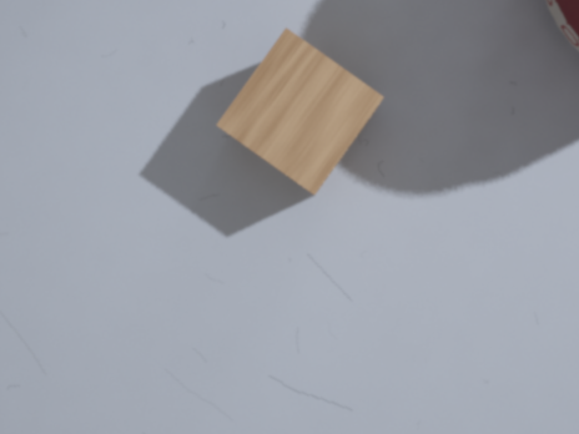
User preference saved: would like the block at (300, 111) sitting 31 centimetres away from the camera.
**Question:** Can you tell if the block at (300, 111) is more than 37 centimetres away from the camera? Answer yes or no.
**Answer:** no

